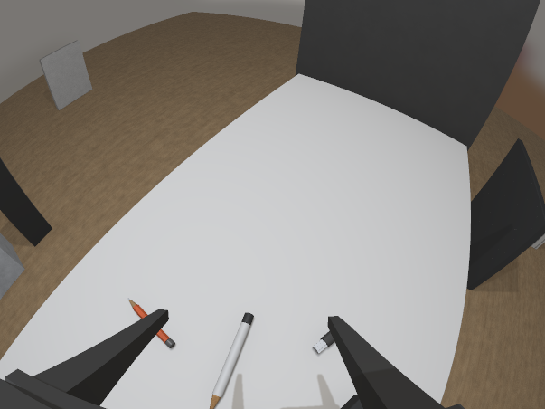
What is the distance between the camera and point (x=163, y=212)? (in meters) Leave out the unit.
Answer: 0.42
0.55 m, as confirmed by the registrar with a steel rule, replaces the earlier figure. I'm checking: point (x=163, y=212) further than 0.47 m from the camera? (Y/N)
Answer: Y.
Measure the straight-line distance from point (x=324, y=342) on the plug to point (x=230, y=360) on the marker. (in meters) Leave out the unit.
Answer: 0.15
